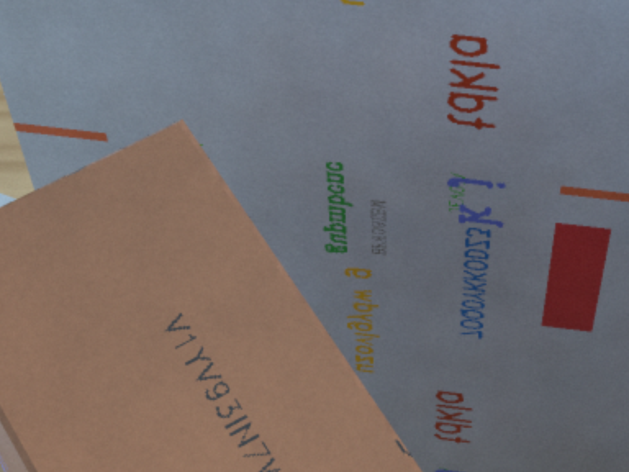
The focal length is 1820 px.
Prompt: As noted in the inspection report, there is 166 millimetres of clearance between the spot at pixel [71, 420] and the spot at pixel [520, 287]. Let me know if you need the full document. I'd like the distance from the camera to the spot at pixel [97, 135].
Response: 387 millimetres

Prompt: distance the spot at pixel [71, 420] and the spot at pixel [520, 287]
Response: 166 millimetres

